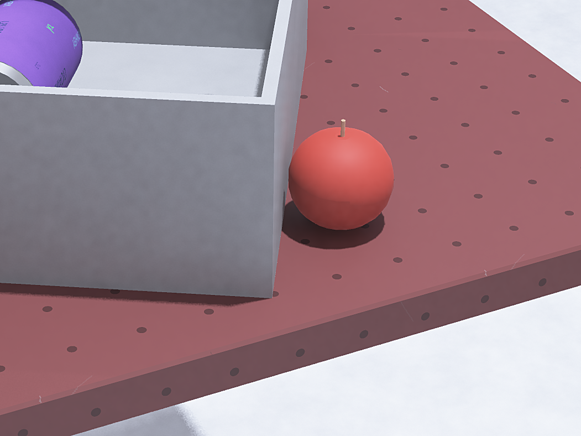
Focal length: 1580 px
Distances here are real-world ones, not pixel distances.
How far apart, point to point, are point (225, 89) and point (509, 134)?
19.1 cm
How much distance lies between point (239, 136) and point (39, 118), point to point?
10.3 cm
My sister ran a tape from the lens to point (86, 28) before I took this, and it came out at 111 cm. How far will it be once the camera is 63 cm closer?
48 cm
